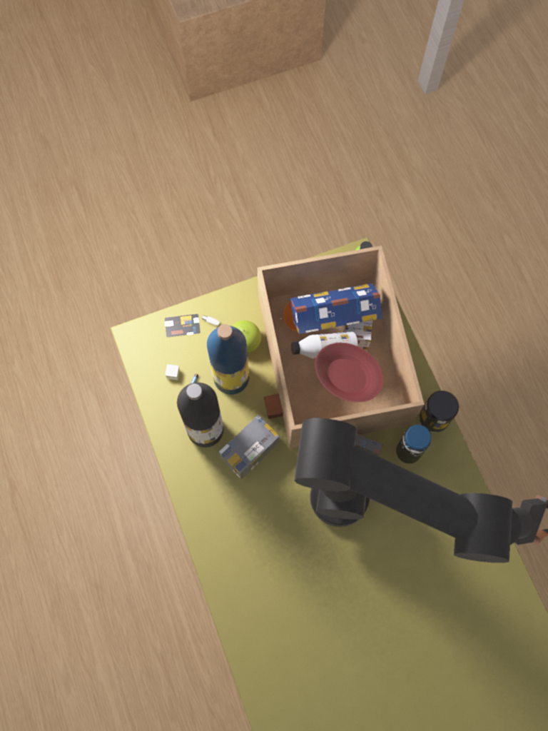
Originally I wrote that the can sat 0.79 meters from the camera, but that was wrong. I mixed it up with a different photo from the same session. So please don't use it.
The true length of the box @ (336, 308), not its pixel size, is 0.21 meters.
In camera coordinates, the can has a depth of 1.87 meters.
